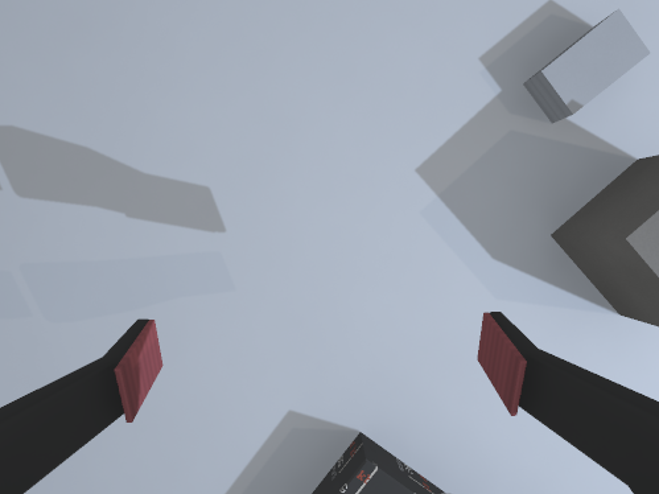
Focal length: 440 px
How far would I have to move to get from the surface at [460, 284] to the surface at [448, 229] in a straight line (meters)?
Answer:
Roughly 0.026 m.
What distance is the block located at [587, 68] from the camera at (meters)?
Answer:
Roughly 0.186 m.
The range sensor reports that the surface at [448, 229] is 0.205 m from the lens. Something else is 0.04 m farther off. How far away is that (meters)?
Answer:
0.245 m.
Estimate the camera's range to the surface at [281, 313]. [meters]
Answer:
Roughly 0.205 m.
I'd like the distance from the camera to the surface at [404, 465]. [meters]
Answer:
Roughly 0.207 m.
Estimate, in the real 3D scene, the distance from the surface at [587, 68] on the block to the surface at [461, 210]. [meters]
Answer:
Roughly 0.073 m.
